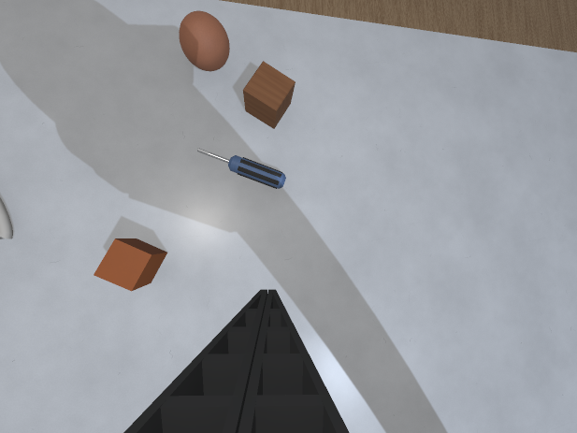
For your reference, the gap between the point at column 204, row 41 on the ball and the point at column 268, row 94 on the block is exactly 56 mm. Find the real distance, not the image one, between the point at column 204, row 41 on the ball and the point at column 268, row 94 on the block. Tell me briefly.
I get 56 mm.
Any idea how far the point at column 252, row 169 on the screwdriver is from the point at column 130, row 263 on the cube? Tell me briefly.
101 mm
